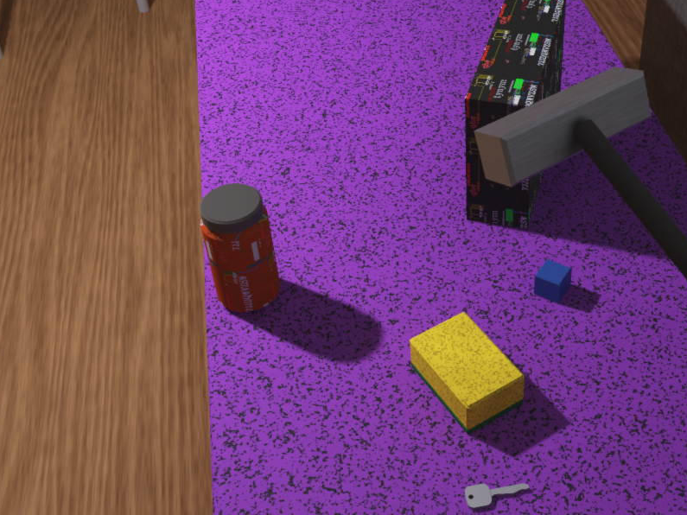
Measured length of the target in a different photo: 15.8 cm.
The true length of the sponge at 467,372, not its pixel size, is 9.7 cm.
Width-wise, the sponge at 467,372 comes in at 6.7 cm.
